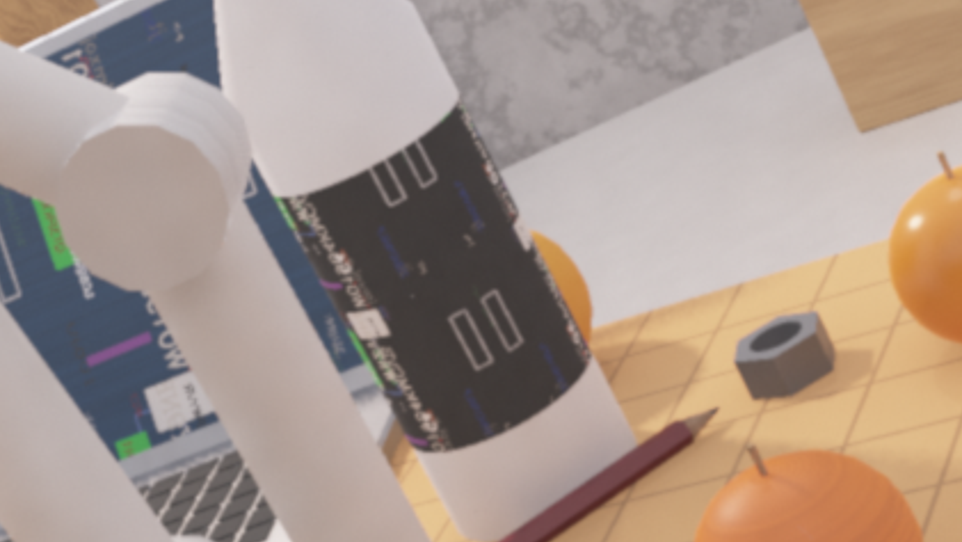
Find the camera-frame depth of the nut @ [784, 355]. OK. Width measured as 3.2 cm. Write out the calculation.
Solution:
Actual size ≈ 3.2 cm (your figure)
Edges: (743, 377), (829, 334)
Size in pixels = √((829 - 743)² + (377 - 334)²) = 96 px
Focal length ≈ 2390 px
Distance from the camera = focal length × actual size / size in pixels = 2390 × 3.2 / 96 = 79.7 cm
